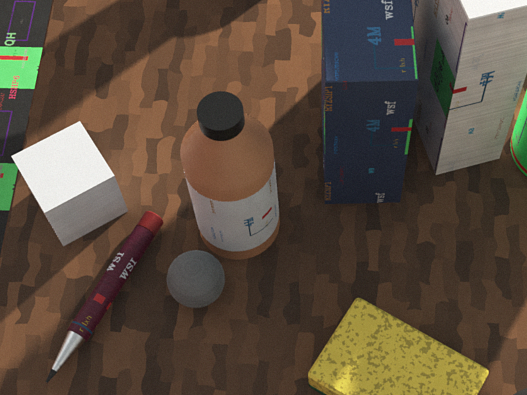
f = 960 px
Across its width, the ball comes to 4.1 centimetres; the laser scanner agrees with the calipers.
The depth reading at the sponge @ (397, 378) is 66.5 centimetres.
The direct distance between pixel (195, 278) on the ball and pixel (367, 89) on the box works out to 18.6 centimetres.
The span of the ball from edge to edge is 4.1 centimetres.
